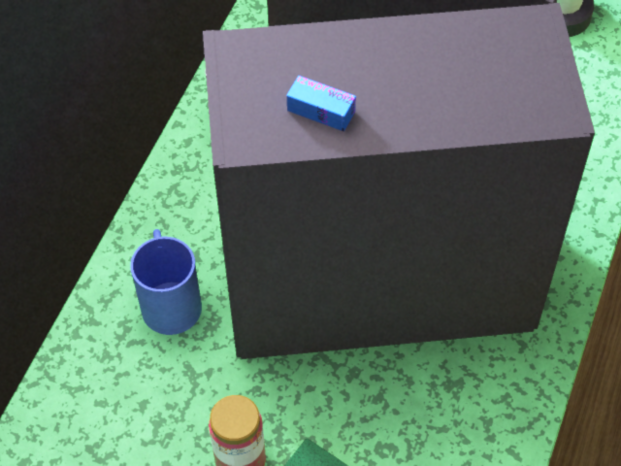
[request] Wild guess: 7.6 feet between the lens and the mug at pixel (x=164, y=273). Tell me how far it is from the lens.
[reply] 5.6 feet
